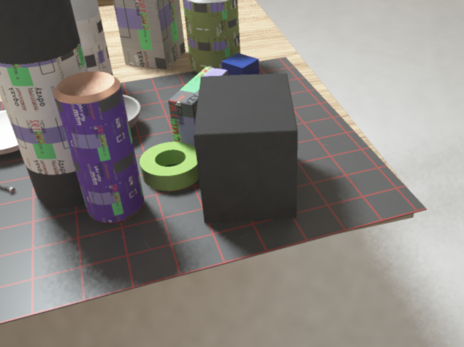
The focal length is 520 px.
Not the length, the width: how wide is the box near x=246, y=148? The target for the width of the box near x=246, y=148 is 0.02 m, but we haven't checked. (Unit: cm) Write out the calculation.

Depth: about 44.5 cm
Edge pixels: (195, 149), (297, 146)
Span in pixels = sqrt((297 - 195)^2 + (149 - 146)^2) = 102 px
Actual span = depth * span in pixels / focal length = 44.5 * 102 / 520 = 8.7 cm
